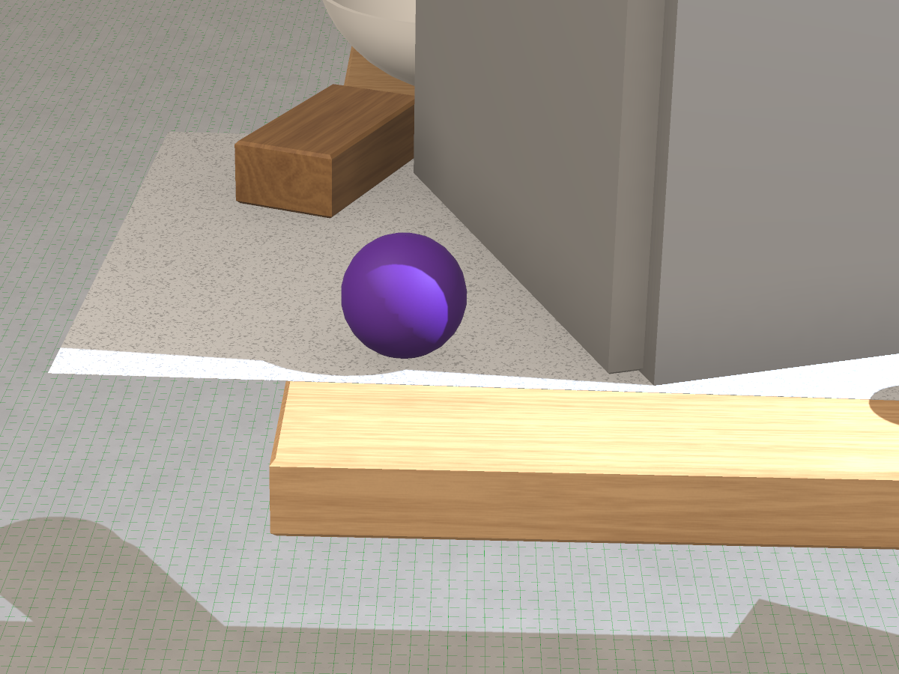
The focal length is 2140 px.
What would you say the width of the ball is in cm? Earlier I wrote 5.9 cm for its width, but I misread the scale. About 4.6 cm across.
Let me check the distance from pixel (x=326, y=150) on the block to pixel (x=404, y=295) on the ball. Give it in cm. About 17.5 cm apart.
